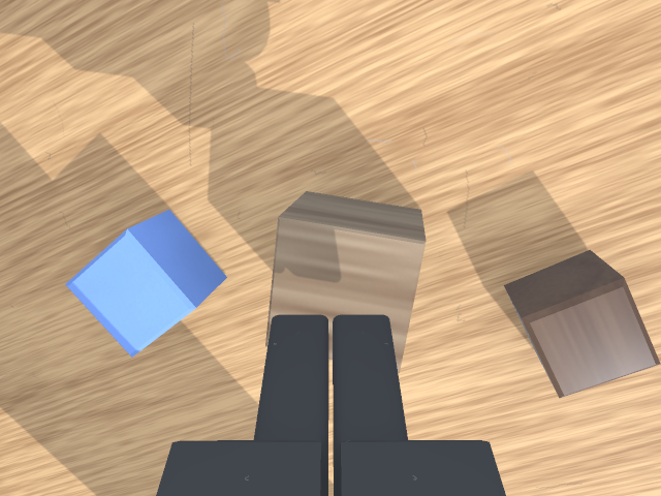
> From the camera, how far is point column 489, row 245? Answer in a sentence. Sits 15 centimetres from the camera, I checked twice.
In camera coordinates, point column 489, row 245 has a depth of 15 centimetres.
